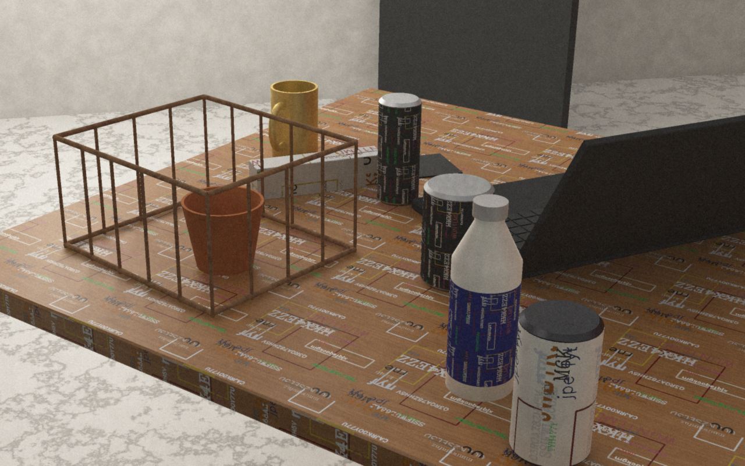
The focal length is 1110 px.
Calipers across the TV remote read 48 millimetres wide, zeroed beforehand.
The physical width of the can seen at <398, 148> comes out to 52 millimetres.
